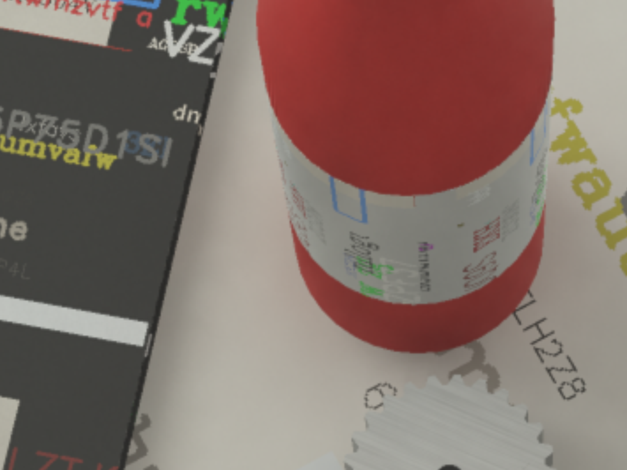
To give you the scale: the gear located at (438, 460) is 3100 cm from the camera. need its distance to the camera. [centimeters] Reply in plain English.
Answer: I think there's been a mix-up: it looks like 74.5 cm, not 3100 cm.
